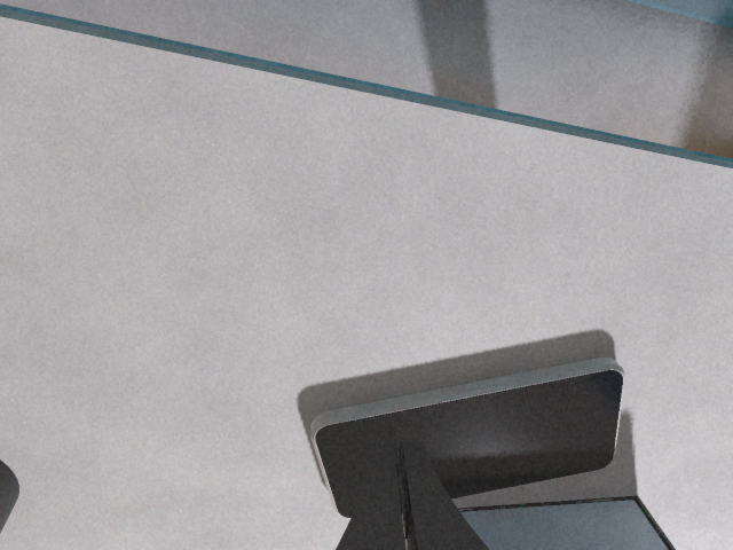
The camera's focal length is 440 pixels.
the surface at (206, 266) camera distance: 16.4 cm
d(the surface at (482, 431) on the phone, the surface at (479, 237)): 9.4 cm
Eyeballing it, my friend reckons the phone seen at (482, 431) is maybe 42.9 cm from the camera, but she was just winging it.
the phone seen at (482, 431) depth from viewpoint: 20.4 cm
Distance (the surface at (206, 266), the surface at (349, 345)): 6.5 cm
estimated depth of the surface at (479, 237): 16.8 cm
